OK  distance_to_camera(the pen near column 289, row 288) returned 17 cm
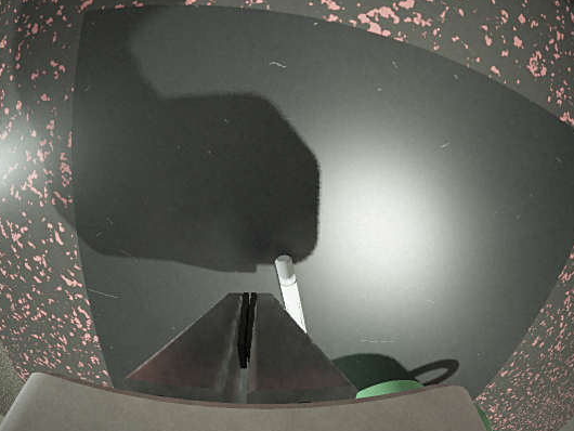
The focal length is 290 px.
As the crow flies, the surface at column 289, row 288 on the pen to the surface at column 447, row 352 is 16.6 cm.
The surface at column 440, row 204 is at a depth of 16.2 cm.
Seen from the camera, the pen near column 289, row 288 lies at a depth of 17 cm.
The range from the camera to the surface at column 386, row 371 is 21.7 cm.
